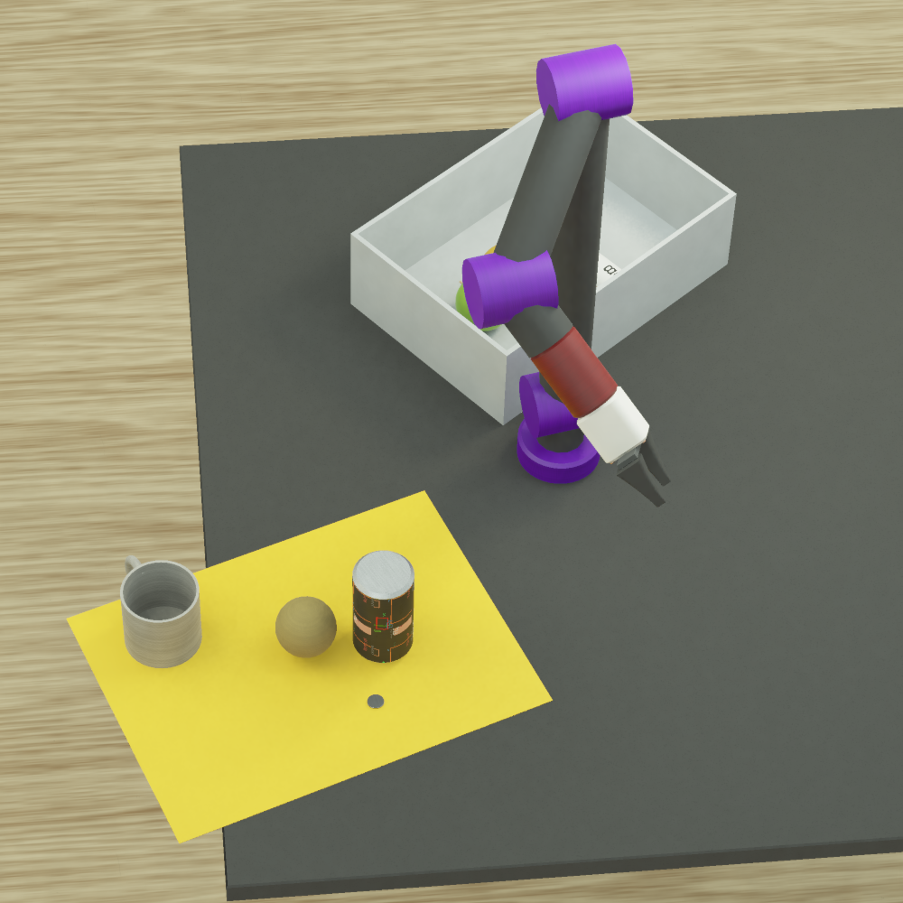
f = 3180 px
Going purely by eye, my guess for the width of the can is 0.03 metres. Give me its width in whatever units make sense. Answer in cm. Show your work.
Depth ~ 338.9 cm
Opposite edges: (352, 606), (413, 606)
Apparent size = 413 - 352 = 61 px
Physical size = depth * apparent size / focal length = 338.9 * 61 / 3180 = 6.5 cm
